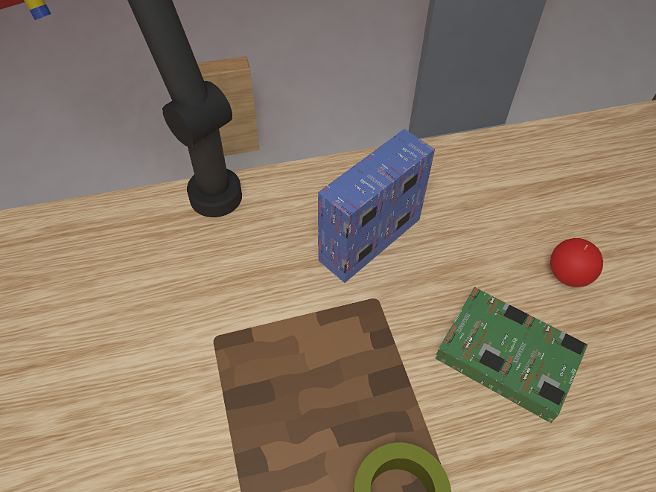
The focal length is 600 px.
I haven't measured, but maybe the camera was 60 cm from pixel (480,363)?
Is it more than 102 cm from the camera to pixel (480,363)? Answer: no
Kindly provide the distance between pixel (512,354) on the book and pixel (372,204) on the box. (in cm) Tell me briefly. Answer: Close to 28.2 cm.
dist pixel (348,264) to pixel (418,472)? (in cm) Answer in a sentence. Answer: My estimate is 30.2 cm.
